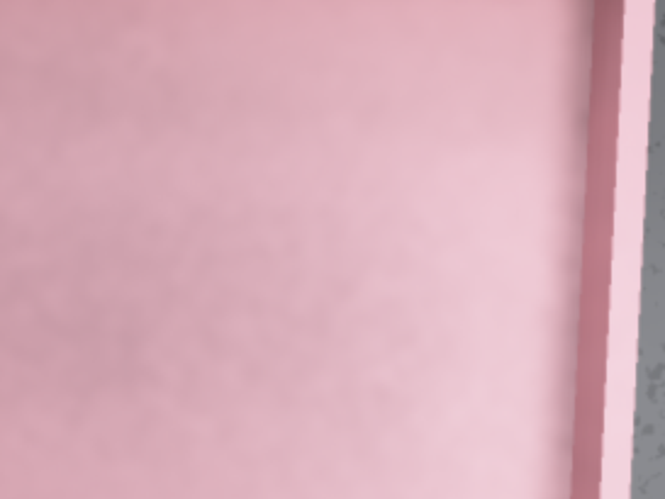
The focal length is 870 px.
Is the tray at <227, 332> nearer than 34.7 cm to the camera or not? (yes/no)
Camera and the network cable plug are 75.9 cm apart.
yes
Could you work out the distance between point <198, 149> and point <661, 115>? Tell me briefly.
The distance is about 12.2 cm.
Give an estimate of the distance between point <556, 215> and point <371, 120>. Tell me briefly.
My estimate is 5.4 cm.
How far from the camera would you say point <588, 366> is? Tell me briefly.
Depth: 21.7 cm.
